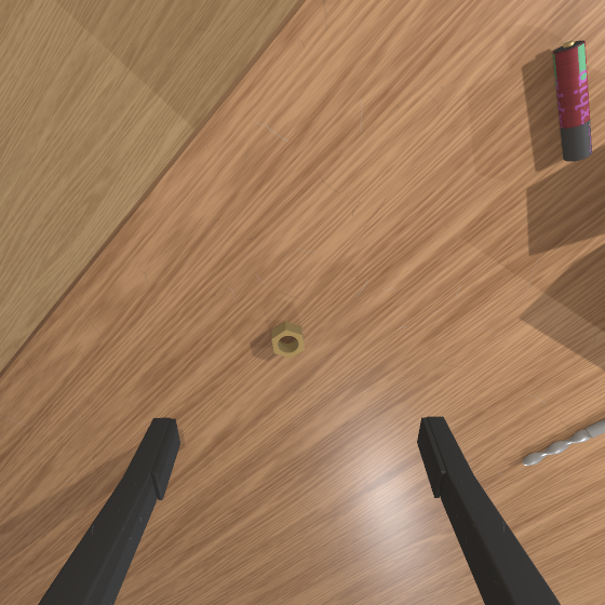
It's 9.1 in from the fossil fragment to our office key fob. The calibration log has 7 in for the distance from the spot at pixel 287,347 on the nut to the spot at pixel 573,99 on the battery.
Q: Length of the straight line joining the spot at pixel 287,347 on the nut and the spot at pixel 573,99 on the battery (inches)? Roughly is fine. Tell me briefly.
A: 7 in
